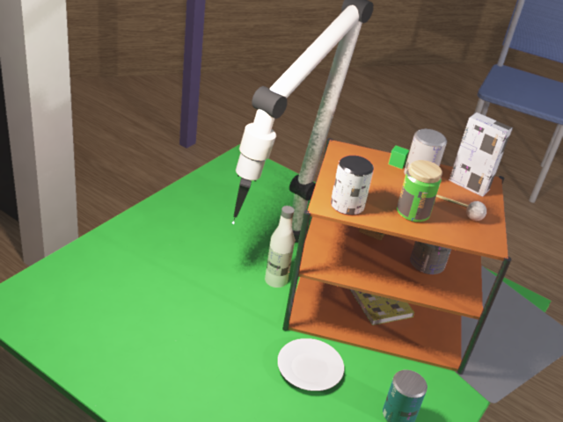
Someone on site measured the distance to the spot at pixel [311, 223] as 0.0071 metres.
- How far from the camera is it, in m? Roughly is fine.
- It looks closer to 1.8 metres, so I'd double-check that 0.0071 metres.
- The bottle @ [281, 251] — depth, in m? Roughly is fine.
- 1.8 metres.
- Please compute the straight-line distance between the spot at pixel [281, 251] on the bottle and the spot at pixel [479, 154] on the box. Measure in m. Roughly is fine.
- 0.5 metres.
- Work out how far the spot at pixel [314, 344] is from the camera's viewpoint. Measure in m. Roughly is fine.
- 1.7 metres.
